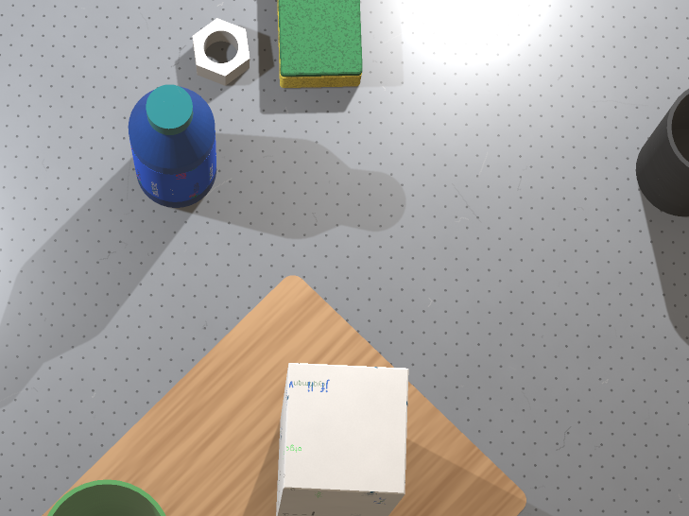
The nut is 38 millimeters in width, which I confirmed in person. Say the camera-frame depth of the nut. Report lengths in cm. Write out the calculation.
True span ≈ 3.8 cm (from the question)
Opposite edges: (195, 55), (247, 48)
Apparent span = √((247 − 195)² + (55 − 48)²) = 52 px
Focal length ≈ 1770 px
Distance from the camera = focal length × true span ÷ apparent span = 1770 × 3.8 ÷ 52 = 129.3 cm
